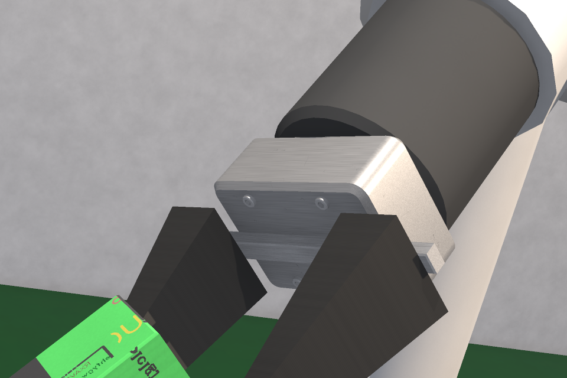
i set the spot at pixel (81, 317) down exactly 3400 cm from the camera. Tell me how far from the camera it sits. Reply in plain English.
About 3439 mm, going by the photo. Is 3400 cm a typo?

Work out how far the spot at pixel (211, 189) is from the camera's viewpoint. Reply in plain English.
Around 3581 mm.

